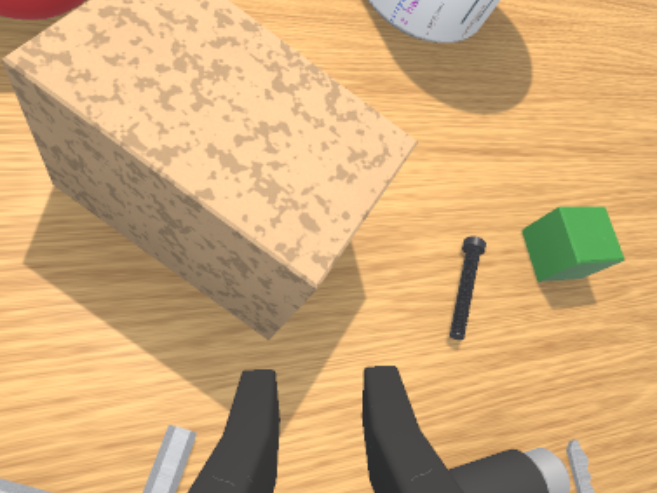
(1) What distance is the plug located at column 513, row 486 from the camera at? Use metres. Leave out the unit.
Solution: 0.15
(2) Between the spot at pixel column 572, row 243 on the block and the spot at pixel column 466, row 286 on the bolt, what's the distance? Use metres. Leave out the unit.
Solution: 0.046
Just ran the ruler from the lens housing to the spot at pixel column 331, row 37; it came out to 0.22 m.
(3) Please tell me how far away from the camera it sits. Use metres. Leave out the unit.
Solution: 0.22
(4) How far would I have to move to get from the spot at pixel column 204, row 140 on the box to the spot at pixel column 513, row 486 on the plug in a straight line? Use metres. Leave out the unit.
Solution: 0.131
